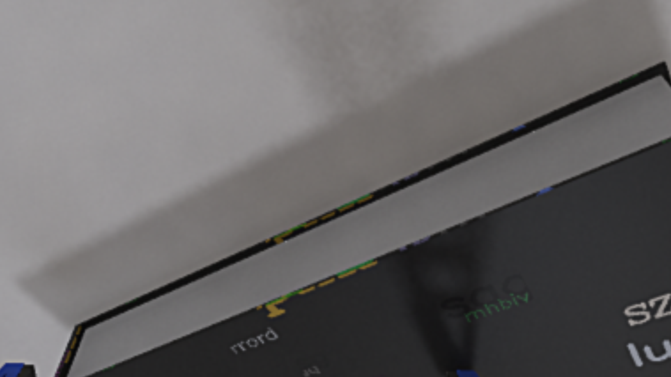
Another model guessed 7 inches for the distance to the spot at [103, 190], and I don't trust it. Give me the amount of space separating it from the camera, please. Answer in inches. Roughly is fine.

6

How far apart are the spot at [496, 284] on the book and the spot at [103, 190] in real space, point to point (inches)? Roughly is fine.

4

